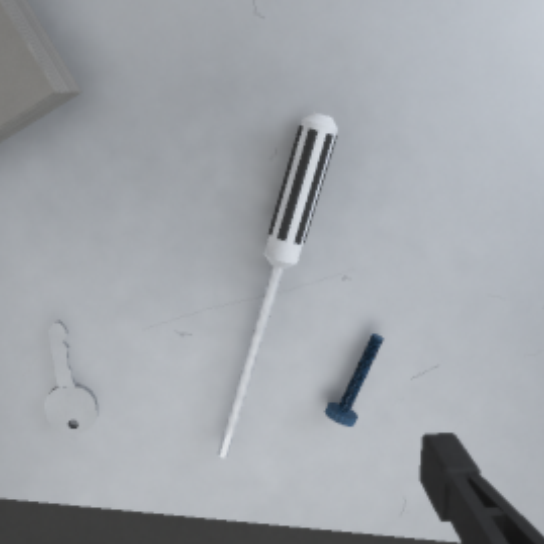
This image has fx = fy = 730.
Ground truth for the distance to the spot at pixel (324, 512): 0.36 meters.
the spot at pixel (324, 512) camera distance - 0.36 meters
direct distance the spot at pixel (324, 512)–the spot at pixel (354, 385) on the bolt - 0.075 meters
